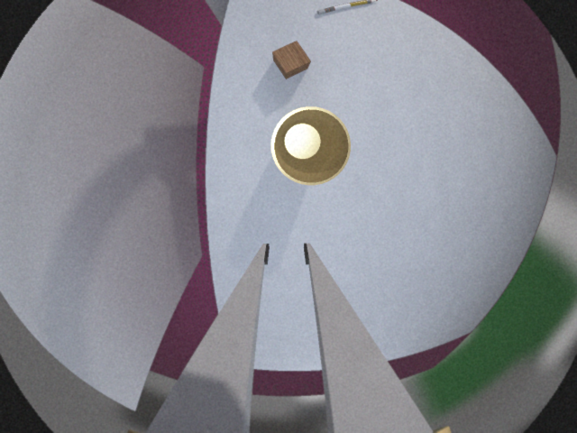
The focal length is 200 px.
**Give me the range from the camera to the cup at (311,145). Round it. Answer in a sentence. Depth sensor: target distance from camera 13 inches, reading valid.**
You said it's 13 inches.

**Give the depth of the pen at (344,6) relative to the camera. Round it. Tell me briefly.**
8 inches.

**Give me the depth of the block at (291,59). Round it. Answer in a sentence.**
The camera is 9 inches from the block at (291,59).

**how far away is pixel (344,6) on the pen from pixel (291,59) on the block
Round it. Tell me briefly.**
7 inches

